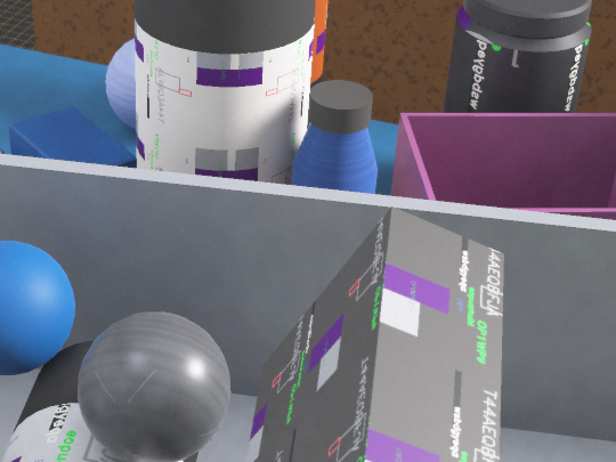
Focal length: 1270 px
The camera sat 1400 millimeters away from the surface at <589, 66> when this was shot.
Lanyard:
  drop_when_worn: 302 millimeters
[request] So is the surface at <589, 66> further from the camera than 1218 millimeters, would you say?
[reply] Yes
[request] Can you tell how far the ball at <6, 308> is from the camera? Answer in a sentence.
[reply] The z-distance from the camera to the ball at <6, 308> is 703 millimeters.
